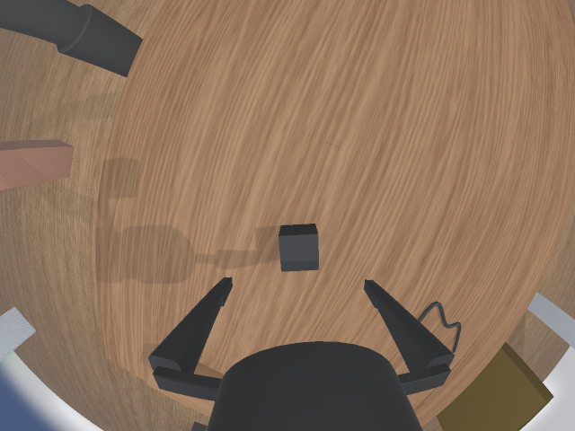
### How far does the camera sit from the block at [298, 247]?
212mm

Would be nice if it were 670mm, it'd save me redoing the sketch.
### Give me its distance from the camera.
212mm

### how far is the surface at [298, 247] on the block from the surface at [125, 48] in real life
447mm

